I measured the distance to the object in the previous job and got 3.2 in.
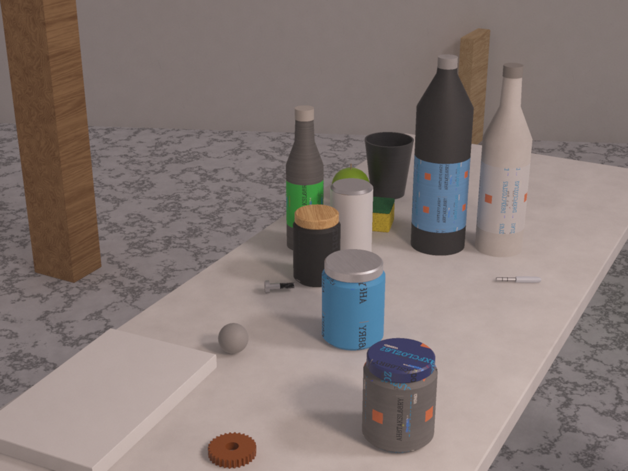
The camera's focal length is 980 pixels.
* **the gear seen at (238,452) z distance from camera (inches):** 42.3
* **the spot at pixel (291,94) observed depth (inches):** 184.9
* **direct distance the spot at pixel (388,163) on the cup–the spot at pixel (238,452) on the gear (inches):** 31.5
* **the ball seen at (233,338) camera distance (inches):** 49.8
